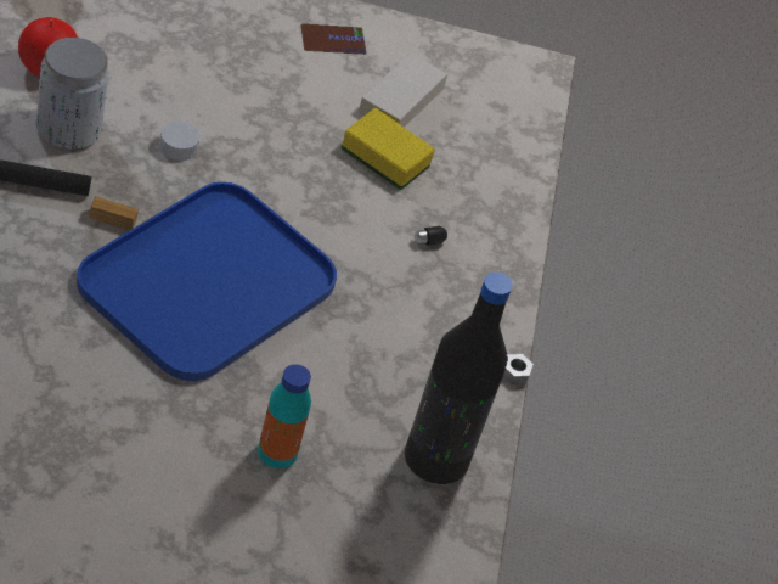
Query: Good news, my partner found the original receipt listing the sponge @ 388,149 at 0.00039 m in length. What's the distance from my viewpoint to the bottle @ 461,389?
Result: ~2.14 m
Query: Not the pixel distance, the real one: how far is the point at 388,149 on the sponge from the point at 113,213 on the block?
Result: ~0.37 m
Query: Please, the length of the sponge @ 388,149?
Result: 0.00039 m can't be right. It looks like about 0.11 m.
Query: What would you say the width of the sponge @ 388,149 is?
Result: ~0.07 m
